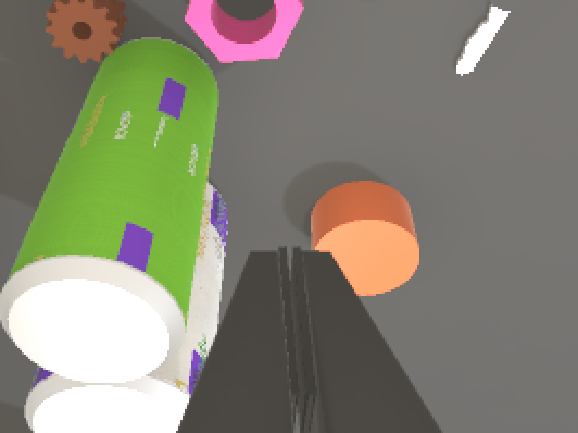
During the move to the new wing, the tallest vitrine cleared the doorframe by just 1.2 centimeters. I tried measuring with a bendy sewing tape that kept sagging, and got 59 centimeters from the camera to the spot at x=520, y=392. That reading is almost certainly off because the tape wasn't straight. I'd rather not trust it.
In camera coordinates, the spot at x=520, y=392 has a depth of 44 centimeters.
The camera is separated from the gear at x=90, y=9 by 25 centimeters.
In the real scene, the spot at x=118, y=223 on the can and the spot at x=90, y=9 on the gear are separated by 10 centimeters, point to point.
